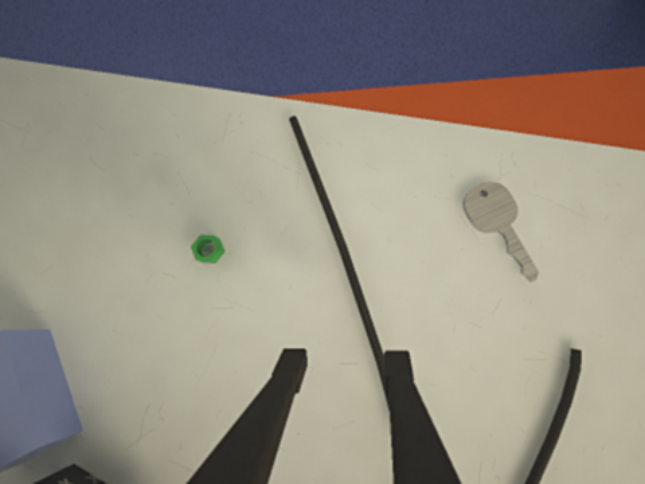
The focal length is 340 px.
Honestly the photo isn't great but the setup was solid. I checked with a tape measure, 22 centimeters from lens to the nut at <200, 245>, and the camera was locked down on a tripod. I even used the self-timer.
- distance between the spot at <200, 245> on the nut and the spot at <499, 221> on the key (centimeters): 19
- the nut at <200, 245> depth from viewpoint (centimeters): 22
